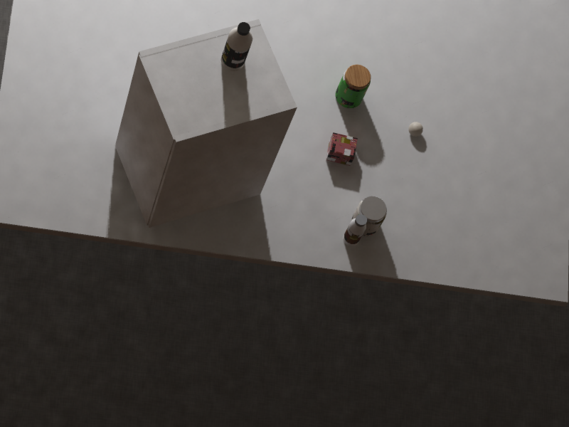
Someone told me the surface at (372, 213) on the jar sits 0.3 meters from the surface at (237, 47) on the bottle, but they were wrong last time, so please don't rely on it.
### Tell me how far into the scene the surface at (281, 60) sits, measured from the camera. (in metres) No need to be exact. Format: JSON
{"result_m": 5.6}

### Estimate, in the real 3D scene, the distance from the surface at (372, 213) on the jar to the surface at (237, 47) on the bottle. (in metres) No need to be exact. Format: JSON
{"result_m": 0.7}

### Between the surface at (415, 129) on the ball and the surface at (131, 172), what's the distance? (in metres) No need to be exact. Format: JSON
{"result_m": 0.8}

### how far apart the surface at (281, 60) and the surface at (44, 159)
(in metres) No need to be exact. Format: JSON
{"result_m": 0.7}

